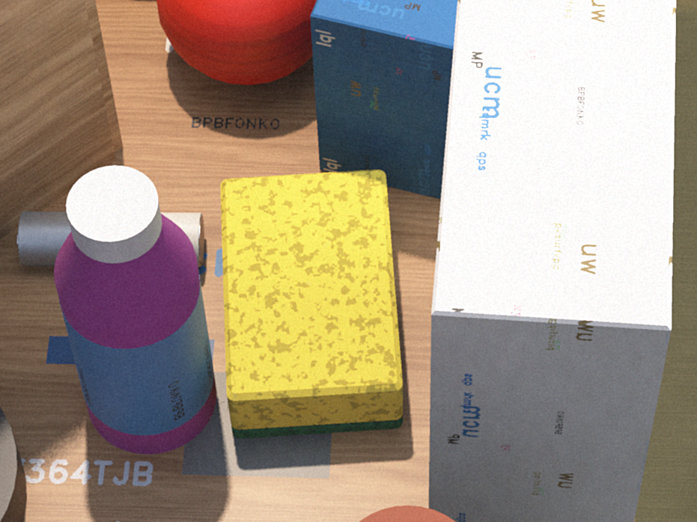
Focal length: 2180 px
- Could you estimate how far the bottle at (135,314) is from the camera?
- 73 centimeters.
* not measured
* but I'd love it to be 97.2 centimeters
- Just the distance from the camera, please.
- 73 centimeters.
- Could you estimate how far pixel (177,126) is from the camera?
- 89 centimeters.
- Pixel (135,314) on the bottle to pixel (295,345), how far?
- 8.4 centimeters.
